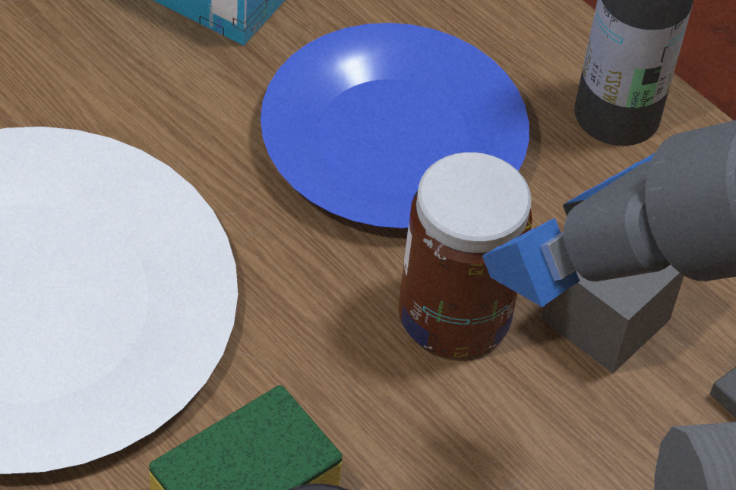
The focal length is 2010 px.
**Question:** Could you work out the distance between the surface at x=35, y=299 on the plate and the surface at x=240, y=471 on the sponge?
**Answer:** 196 mm

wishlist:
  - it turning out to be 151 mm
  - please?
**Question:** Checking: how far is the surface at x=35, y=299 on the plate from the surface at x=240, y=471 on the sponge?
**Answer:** 196 mm

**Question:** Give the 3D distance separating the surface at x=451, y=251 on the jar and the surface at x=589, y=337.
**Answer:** 131 mm

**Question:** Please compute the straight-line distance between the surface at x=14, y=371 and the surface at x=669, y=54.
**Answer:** 465 mm

